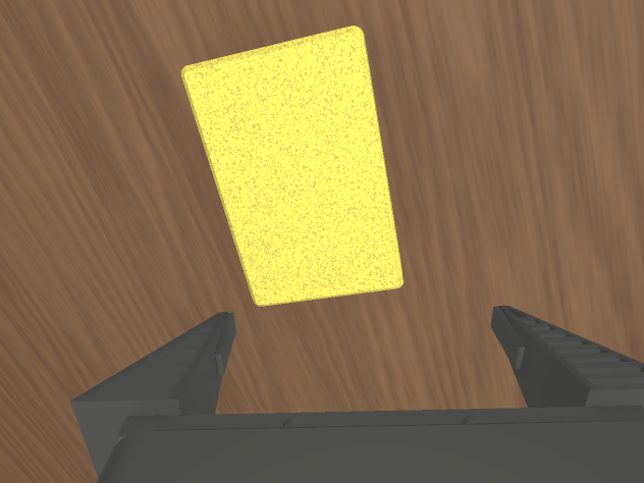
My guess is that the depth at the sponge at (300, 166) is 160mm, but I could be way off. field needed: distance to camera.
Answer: Along the camera's viewing axis, the sponge at (300, 166) is 168mm out.
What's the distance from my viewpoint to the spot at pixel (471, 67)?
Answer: The z-distance from the camera to the spot at pixel (471, 67) is 178mm.
